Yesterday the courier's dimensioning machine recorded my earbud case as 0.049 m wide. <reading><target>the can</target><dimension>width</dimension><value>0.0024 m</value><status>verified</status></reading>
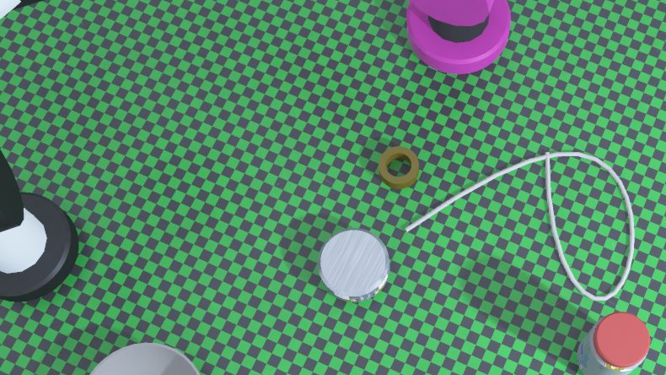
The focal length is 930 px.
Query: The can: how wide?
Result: 0.0024 m can't be right. It looks like about 0.085 m.
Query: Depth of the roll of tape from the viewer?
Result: The camera is 1.164 m from the roll of tape.
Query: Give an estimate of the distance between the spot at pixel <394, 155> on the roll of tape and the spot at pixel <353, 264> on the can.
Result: Somewhere around 0.157 m.
